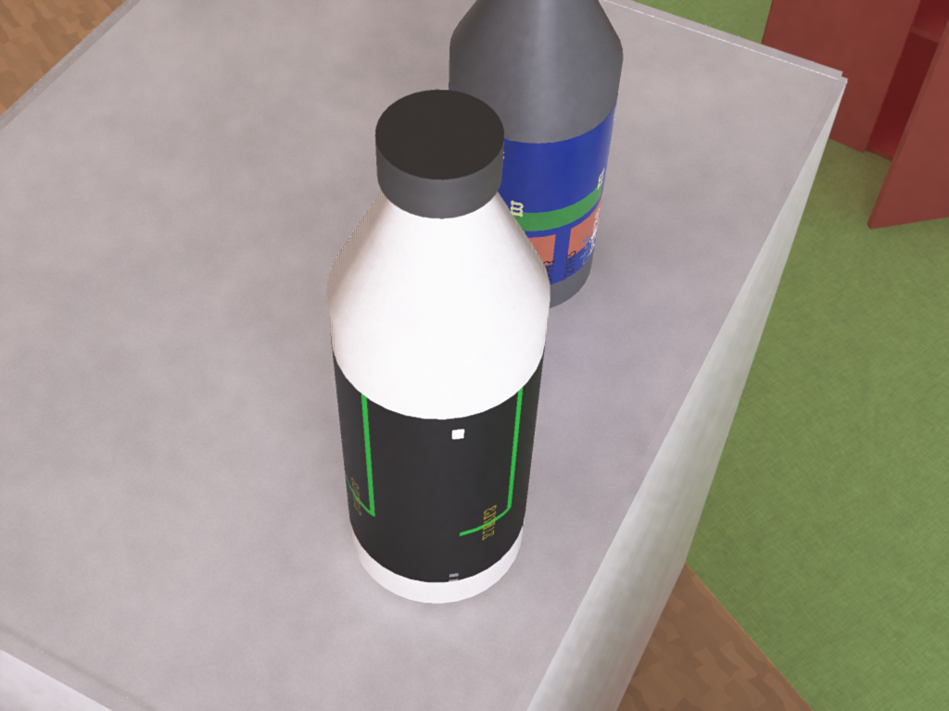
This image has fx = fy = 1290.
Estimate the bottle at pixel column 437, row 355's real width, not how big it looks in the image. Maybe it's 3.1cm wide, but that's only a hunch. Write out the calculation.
Depth ≈ 34.2 cm
Endpoints: (333, 356), (545, 336)
Span in the image = √((545 - 333)² + (356 - 336)²) = 213 px
Real span = depth · span in the image / focal length = 34.2 · 213 / 1290 = 5.6 cm
